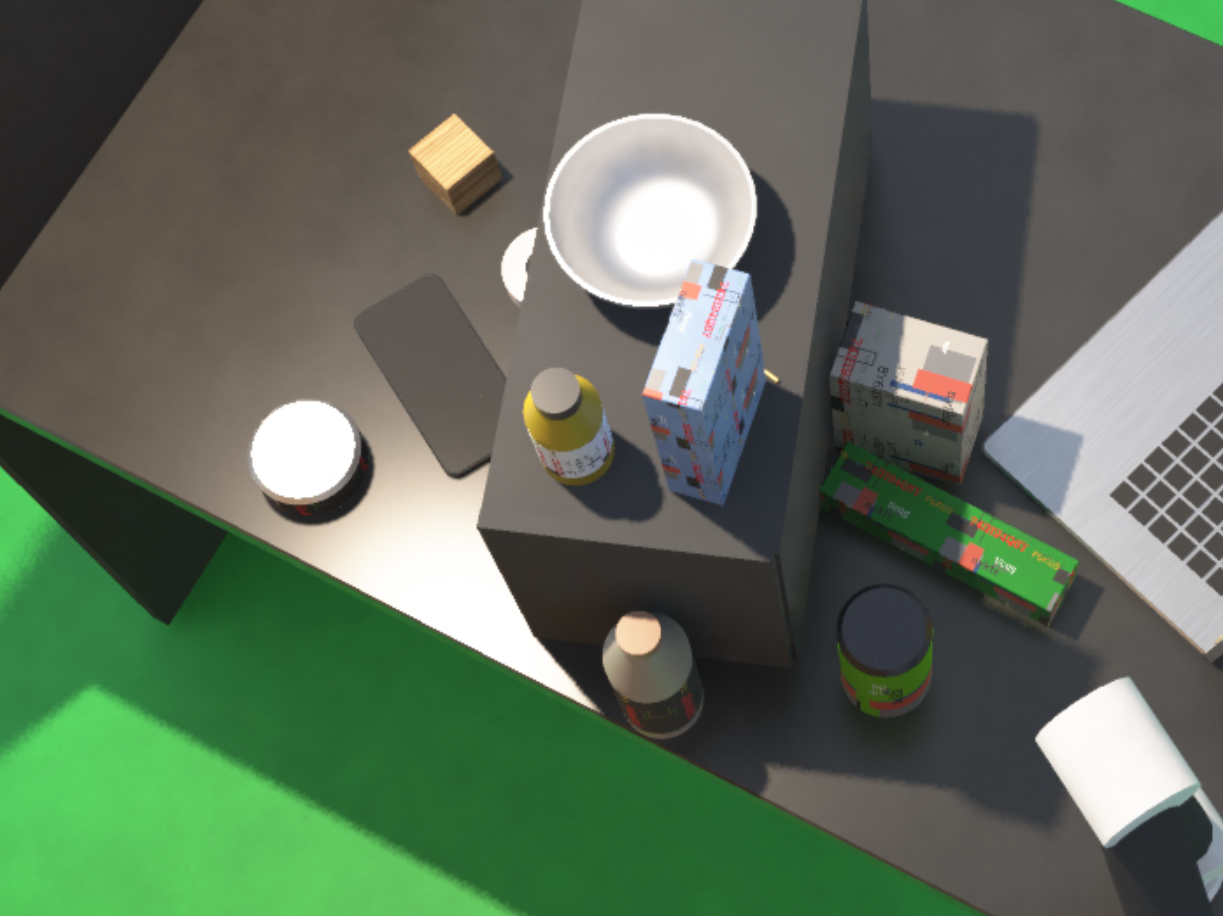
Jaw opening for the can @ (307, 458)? 8 cm.
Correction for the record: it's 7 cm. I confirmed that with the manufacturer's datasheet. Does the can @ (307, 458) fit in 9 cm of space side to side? Yes.
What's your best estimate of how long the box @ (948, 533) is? 16 cm.
